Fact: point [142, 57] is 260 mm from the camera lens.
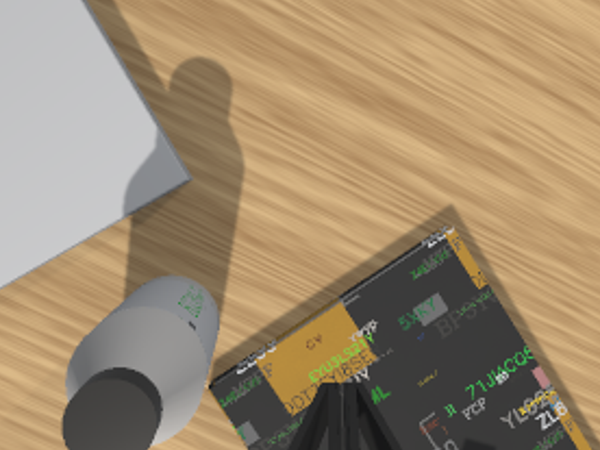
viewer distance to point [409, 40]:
266 mm
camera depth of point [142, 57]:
260 mm
